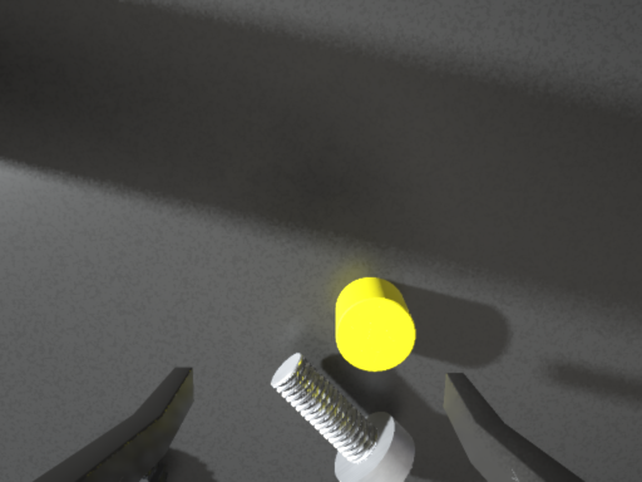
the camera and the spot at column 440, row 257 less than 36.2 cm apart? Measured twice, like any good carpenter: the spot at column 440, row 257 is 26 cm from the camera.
Yes
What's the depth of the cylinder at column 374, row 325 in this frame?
23.1 cm
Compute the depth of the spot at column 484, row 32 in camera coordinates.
23.1 cm
